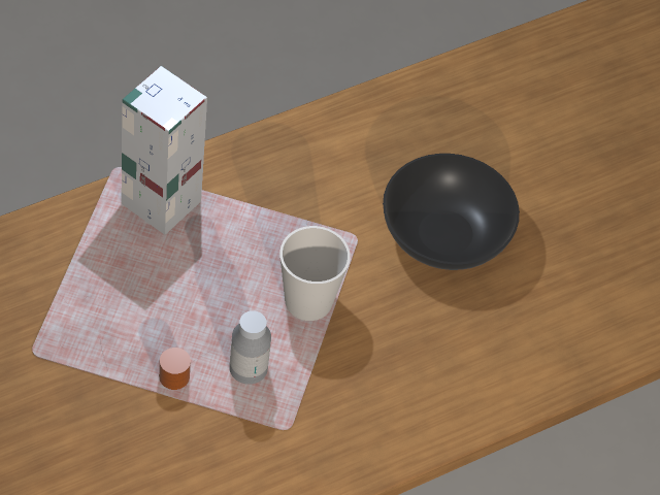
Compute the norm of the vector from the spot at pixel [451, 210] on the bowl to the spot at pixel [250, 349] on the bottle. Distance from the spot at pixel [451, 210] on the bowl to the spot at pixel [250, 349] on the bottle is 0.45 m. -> 0.45 m.
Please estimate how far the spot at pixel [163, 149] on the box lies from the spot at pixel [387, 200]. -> 0.37 m.
